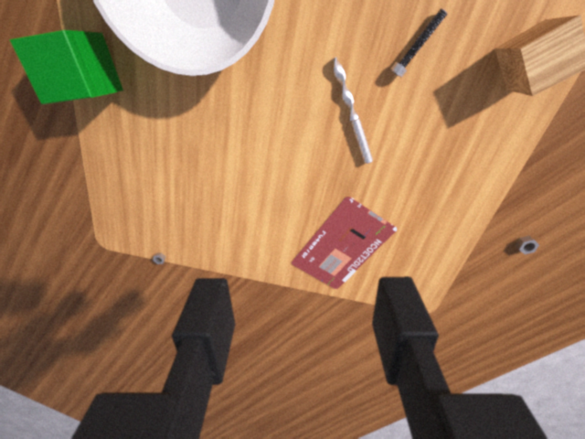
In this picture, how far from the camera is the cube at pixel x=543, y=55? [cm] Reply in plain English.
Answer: It's roughly 16.5 centimetres from the lens.
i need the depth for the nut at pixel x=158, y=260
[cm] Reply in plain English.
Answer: Depth: 29.4 centimetres.
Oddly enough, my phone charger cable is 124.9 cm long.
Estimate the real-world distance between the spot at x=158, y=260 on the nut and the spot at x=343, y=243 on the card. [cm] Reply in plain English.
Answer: Roughly 17.7 centimetres.
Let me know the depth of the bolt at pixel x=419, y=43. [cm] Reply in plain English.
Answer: The camera is 18.5 centimetres from the bolt at pixel x=419, y=43.
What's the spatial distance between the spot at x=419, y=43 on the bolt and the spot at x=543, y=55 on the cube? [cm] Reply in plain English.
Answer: Around 6.5 centimetres.
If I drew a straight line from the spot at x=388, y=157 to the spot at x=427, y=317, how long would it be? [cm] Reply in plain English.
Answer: Just about 17.5 centimetres.
